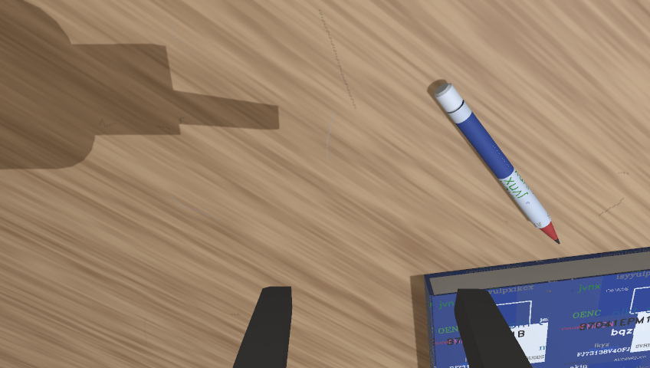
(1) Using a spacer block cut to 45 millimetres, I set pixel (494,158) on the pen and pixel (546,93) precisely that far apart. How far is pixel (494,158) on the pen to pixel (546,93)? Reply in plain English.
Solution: 45 millimetres, going by the figure you gave.
